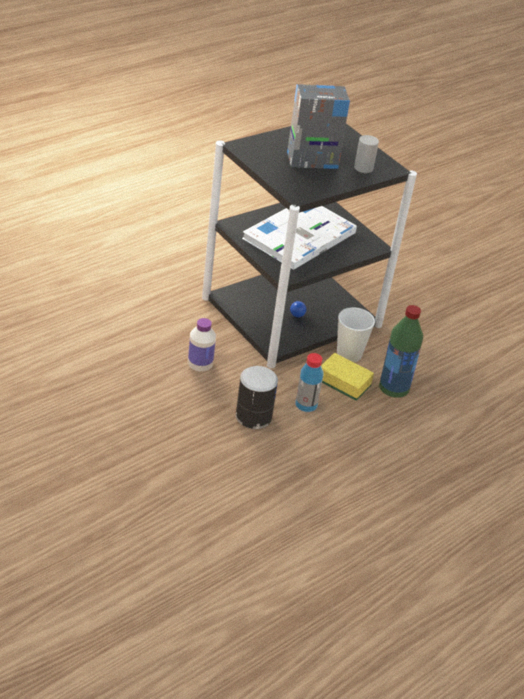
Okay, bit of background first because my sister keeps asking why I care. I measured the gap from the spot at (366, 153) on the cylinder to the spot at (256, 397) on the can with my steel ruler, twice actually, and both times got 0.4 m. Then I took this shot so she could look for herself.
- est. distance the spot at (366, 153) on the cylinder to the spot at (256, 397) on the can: 0.4 m
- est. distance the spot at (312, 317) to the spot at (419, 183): 0.54 m
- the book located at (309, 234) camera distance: 1.75 m
